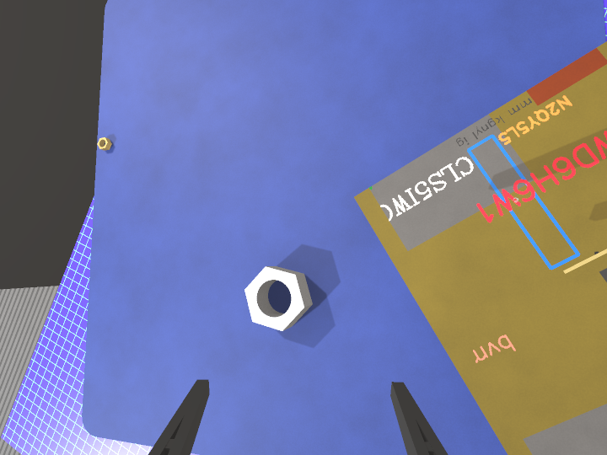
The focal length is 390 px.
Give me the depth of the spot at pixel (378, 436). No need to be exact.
25 cm
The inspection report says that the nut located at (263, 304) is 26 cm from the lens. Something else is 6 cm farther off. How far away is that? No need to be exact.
32 cm
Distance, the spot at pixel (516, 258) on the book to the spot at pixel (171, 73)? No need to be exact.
28 cm
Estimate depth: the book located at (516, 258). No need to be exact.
20 cm
